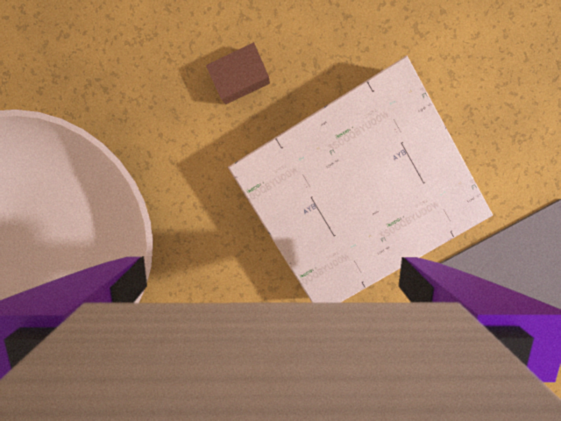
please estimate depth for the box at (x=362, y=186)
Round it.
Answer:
16 cm
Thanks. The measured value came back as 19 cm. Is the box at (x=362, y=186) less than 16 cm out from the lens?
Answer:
No
